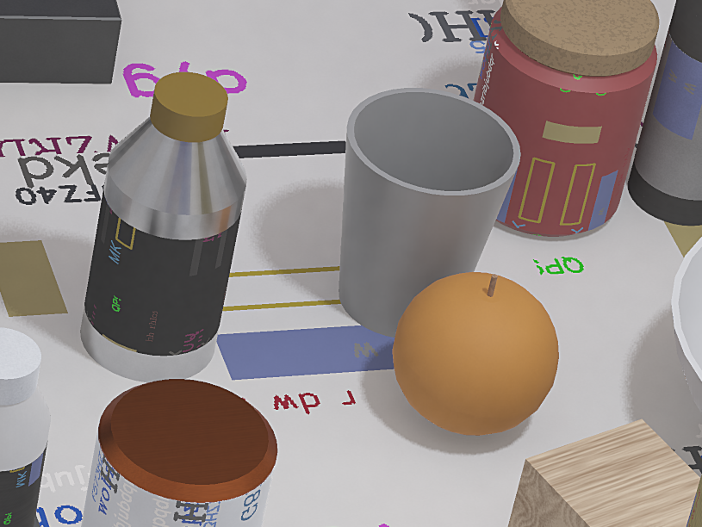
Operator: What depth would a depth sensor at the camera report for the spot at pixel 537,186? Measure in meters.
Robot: 1.75
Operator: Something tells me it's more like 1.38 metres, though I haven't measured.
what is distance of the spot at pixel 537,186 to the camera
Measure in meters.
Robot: 1.75
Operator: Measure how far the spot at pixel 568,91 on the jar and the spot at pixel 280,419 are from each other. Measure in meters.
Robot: 0.2
